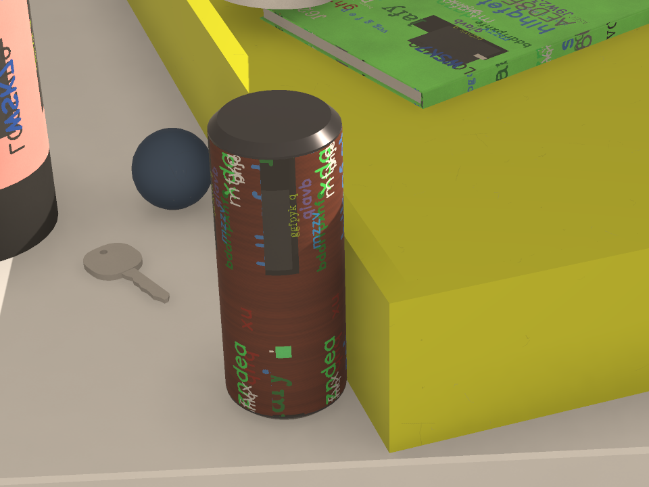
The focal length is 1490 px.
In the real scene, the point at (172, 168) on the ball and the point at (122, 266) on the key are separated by 0.06 meters, point to point.
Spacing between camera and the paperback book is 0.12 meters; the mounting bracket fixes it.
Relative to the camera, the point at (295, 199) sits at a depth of 0.58 meters.
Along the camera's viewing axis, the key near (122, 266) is 0.74 meters out.
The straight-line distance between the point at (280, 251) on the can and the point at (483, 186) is 0.23 meters.
